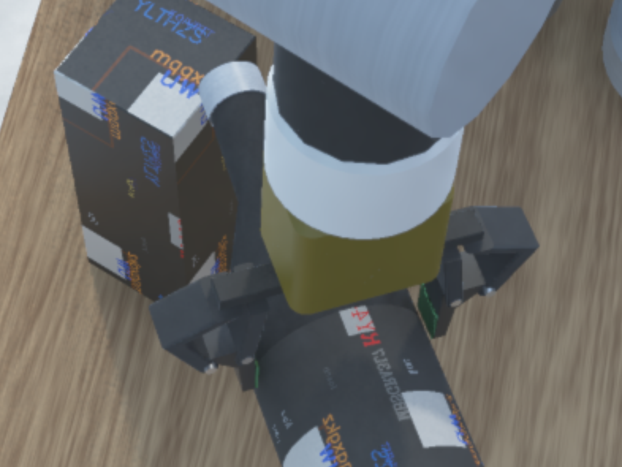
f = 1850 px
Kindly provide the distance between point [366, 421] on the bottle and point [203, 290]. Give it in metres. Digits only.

0.082

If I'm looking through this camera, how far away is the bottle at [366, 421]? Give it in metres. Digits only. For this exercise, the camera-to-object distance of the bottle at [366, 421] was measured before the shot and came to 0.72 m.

0.72

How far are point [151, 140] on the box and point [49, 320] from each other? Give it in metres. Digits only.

0.193

